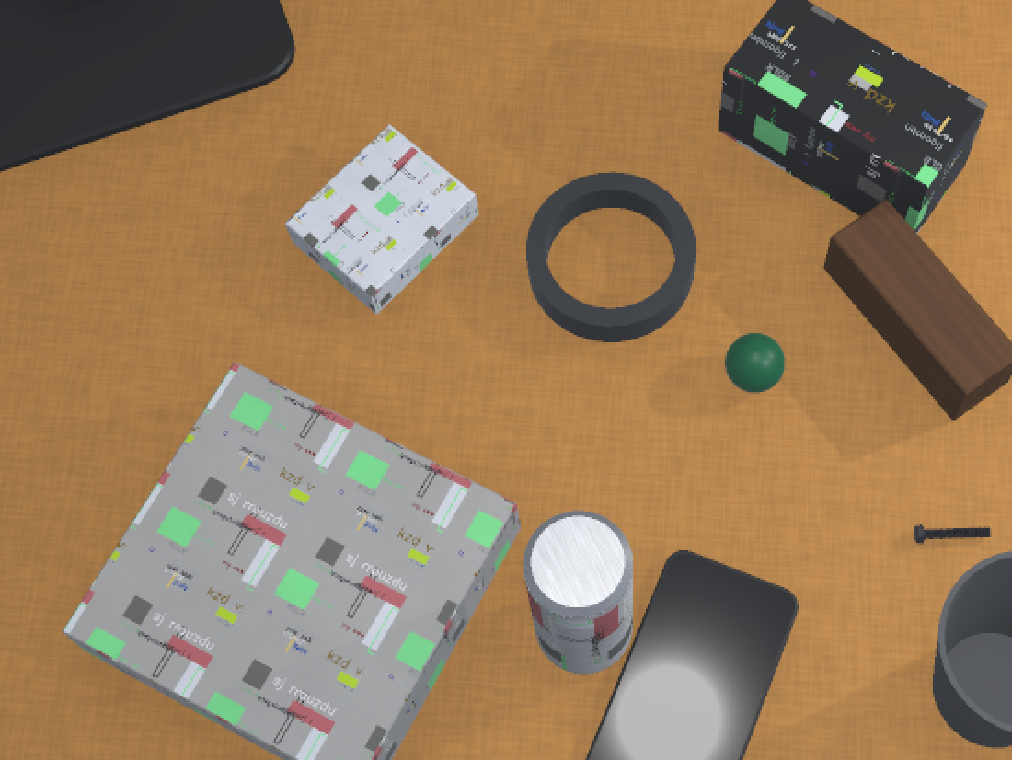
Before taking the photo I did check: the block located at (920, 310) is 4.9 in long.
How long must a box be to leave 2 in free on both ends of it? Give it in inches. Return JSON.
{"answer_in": 8.9}
